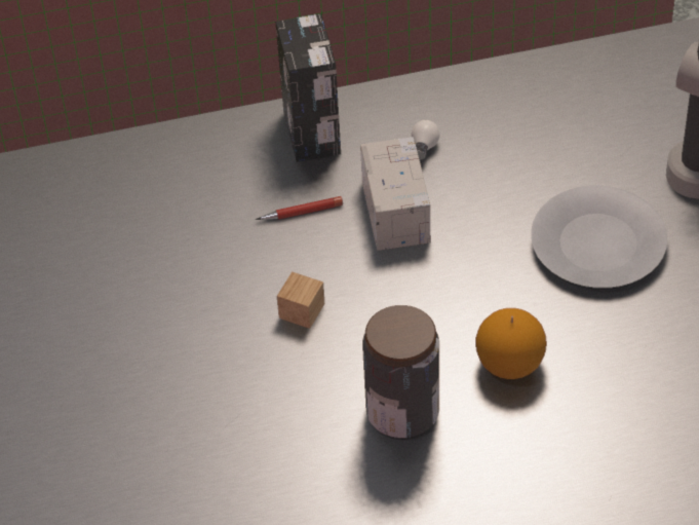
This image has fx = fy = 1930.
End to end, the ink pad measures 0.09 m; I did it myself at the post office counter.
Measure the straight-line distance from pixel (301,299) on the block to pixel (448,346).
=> 0.18 m
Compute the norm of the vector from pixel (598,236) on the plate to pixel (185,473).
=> 0.6 m
